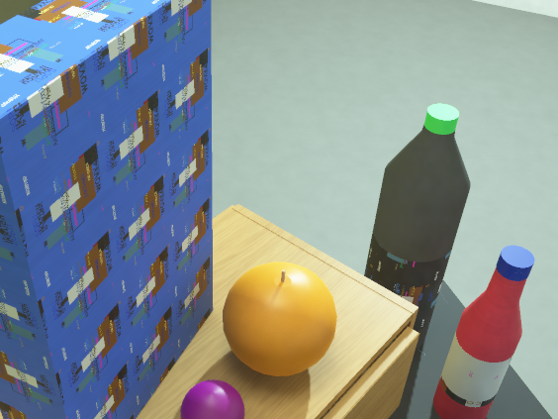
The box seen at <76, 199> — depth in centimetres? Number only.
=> 33.5
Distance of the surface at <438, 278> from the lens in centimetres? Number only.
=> 77.9
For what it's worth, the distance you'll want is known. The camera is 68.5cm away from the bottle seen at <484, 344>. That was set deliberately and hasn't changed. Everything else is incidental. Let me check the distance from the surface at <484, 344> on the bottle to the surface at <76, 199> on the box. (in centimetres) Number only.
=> 47.8
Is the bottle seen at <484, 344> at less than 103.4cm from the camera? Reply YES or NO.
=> YES
